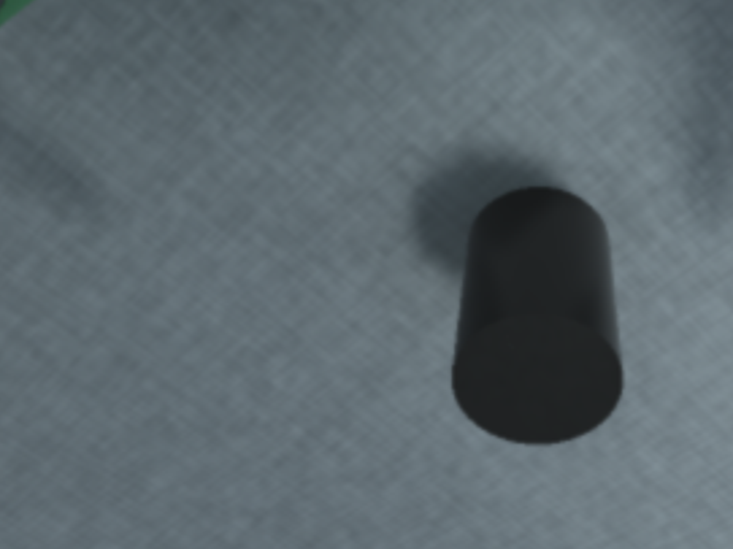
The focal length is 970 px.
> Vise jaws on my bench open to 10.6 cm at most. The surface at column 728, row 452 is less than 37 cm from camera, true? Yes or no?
Yes
